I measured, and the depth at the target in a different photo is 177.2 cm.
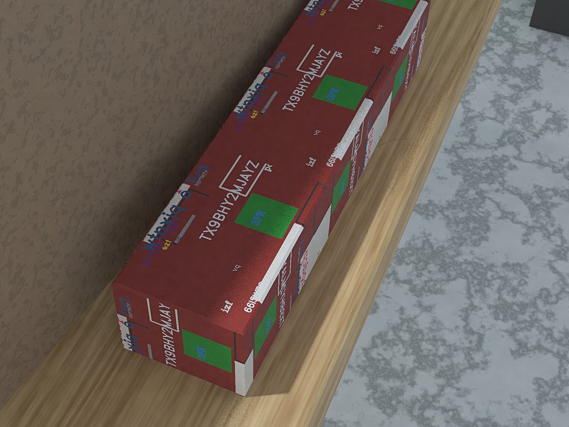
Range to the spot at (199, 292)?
27.7 cm
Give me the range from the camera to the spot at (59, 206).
27.5 cm
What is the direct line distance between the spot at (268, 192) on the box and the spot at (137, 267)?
5.1 cm
